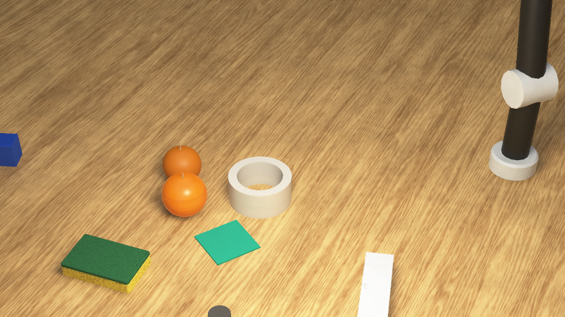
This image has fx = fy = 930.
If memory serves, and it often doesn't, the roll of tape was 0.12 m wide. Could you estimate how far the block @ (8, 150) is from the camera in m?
around 1.59 m
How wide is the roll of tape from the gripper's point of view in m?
around 0.1 m
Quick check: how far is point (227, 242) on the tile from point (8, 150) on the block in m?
around 0.43 m
